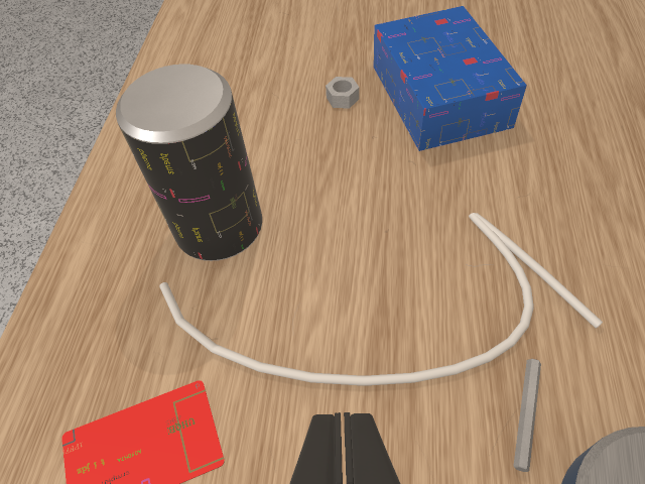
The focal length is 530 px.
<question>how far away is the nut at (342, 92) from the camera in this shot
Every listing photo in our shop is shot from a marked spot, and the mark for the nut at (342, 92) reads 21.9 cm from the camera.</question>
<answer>21.9 cm</answer>
